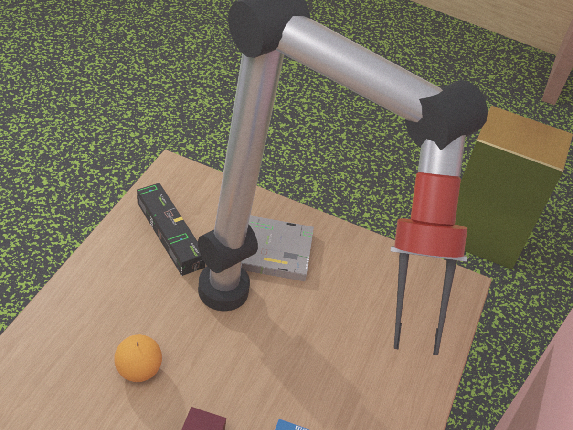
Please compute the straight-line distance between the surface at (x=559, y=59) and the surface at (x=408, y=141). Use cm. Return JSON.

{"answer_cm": 70.5}

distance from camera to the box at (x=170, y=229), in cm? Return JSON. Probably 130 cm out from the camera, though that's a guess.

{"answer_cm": 135.5}

